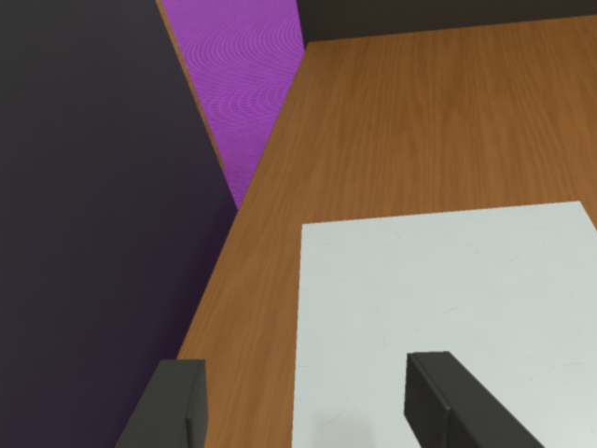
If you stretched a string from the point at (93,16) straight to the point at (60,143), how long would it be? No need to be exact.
Somewhere around 23 cm.
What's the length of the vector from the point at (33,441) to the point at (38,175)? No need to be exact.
I'd say 40 cm.
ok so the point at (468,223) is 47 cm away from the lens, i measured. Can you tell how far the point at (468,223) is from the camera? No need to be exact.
47 cm.
